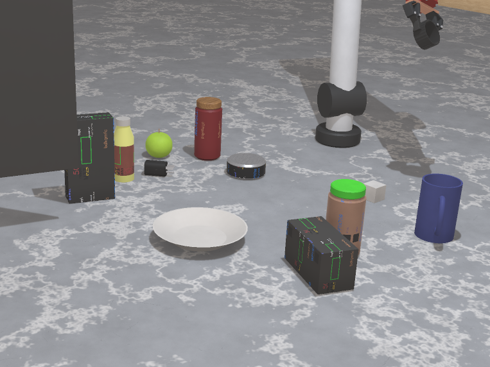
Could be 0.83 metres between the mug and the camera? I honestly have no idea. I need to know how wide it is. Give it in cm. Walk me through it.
Distance ≈ 135.0 cm
Opposite edges: (418, 205), (457, 211)
Size in the image = √((457 − 418)² + (211 − 205)²) = 39 px
Focal length ≈ 760 px
Actual size = distance × size in the image ÷ focal length = 135.0 × 39 ÷ 760 = 6.9 cm
